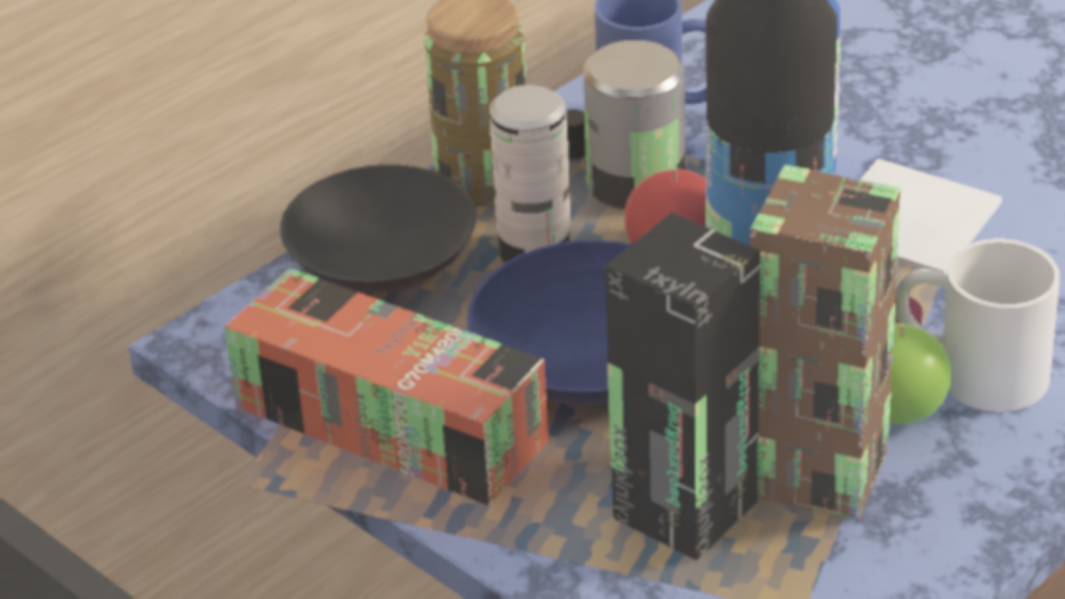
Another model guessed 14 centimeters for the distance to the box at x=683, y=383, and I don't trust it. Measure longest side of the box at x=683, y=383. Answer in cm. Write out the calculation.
Depth ≈ 158.4 cm
Edges: (682, 216), (682, 552)
Span in the image = 552 − 216 = 336 px
Focal length ≈ 2560 px
True span = depth × span in the image ÷ focal length = 158.4 × 336 ÷ 2560 = 20.8 cm
